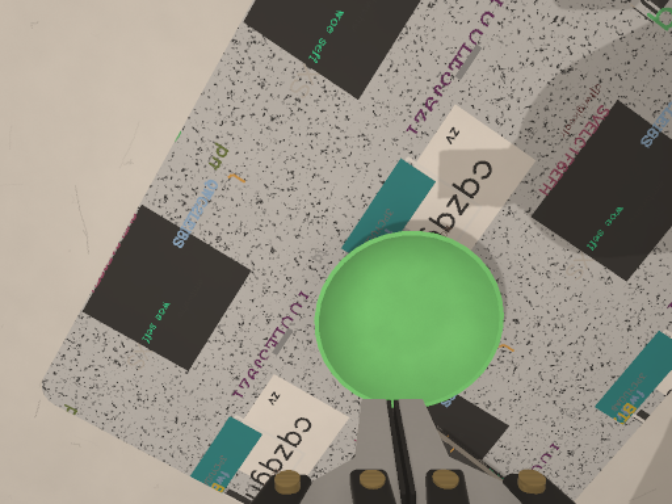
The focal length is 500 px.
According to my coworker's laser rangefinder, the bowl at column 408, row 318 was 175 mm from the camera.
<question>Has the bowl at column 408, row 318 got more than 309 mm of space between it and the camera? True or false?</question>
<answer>False.</answer>
